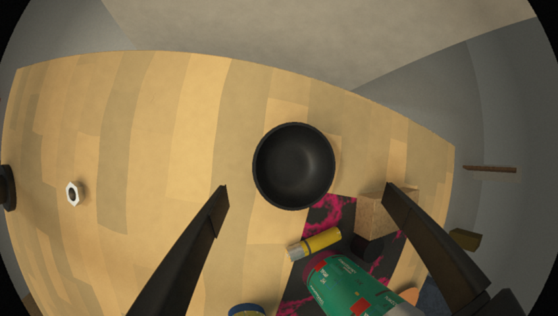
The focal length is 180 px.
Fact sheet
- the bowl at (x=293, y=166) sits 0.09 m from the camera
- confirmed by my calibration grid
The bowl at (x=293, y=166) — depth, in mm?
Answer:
90 millimetres
